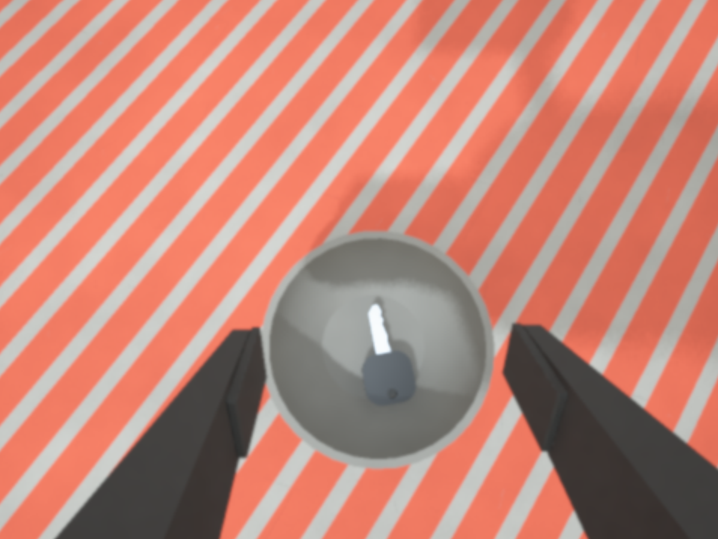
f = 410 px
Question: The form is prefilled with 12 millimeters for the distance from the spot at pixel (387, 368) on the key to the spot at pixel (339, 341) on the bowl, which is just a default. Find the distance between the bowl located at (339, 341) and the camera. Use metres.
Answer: 0.175 meters

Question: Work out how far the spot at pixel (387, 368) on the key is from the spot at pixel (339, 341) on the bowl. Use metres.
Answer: 0.024 meters

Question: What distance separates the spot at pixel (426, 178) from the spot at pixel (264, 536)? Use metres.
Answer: 0.17 meters

